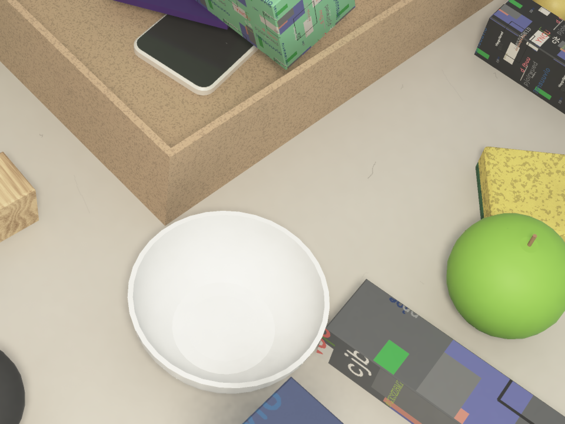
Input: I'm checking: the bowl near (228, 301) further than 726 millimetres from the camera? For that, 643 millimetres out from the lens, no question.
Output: no
